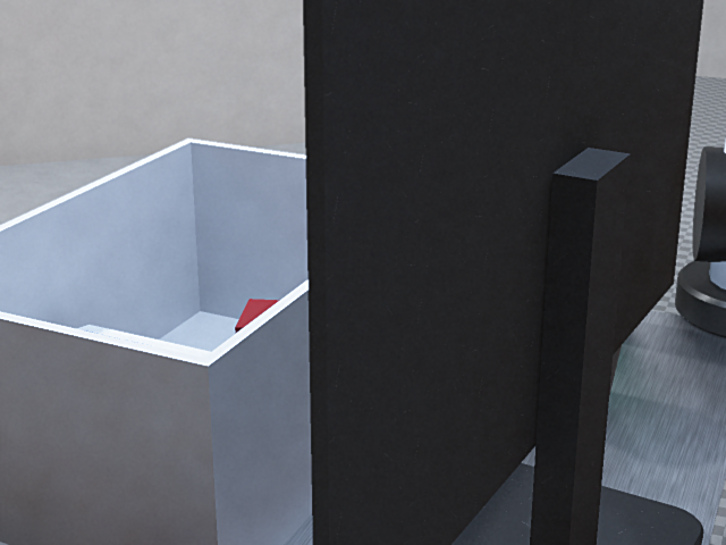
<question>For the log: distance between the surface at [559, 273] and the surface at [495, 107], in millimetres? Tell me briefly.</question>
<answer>Looks like 135 mm.</answer>
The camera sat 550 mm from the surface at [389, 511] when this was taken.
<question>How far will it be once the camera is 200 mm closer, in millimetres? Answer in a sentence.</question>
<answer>It works out to 350 mm.</answer>
